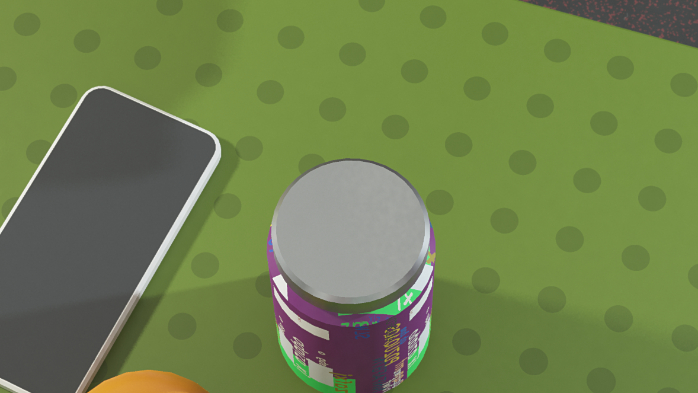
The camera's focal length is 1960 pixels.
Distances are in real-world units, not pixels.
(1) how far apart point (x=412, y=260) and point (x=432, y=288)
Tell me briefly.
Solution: Straight-line distance, point (x=412, y=260) to point (x=432, y=288): 49 mm.
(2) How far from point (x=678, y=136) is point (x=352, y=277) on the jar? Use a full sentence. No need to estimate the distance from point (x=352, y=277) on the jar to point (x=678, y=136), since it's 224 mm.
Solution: In the real scene, point (x=352, y=277) on the jar and point (x=678, y=136) are separated by 224 mm, point to point.
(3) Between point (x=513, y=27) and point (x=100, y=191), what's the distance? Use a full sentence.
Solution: Between point (x=513, y=27) and point (x=100, y=191), the distance is 214 mm.
